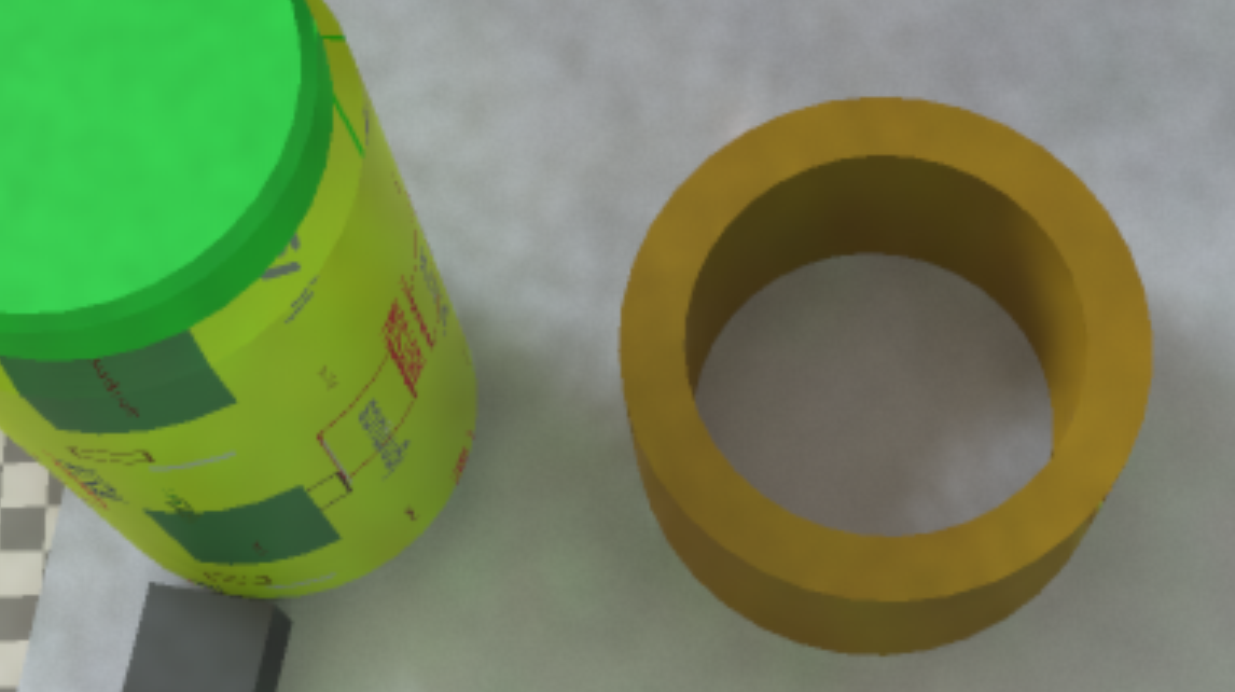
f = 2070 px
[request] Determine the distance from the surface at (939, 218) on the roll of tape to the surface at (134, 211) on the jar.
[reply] Between the surface at (939, 218) on the roll of tape and the surface at (134, 211) on the jar, the distance is 184 millimetres.
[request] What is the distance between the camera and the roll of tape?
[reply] The roll of tape sits 421 millimetres from the camera.
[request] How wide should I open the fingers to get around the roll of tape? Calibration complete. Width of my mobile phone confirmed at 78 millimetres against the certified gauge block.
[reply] The physical width of the roll of tape comes out to 99 millimetres.
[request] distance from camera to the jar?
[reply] The distance from the camera to the jar is 283 millimetres.
